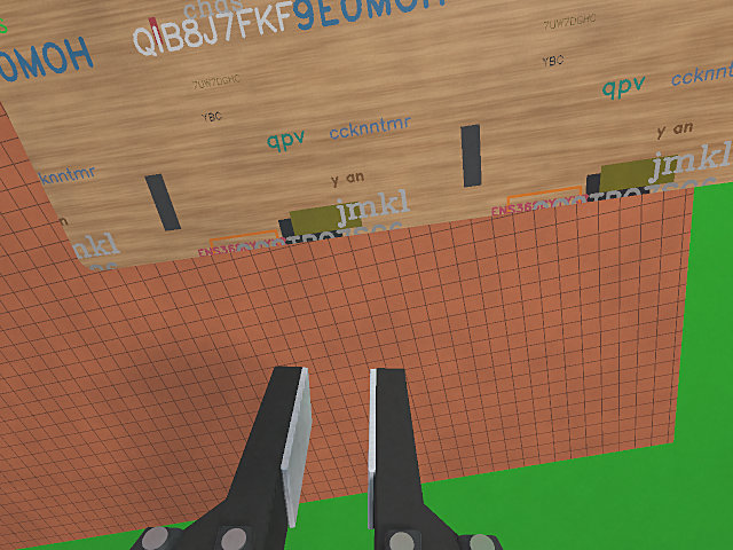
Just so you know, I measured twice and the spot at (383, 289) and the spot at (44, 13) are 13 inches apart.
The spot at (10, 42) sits 13 inches from the camera.
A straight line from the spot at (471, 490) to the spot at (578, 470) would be 17.8 inches long.
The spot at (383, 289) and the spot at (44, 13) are 13 inches apart.
